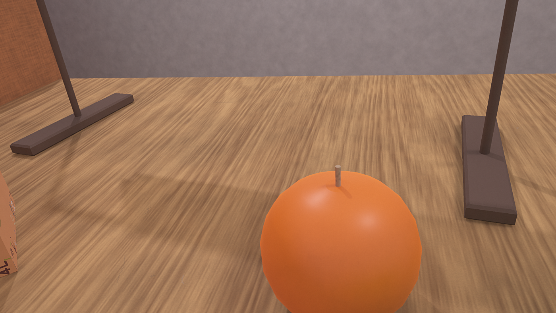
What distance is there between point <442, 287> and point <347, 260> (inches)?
~3.5 inches

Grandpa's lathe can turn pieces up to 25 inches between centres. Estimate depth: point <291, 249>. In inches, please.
~6.8 inches

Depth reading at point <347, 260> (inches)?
~6.5 inches

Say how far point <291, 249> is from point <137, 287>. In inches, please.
~4.6 inches

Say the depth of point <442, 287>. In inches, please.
~8.7 inches

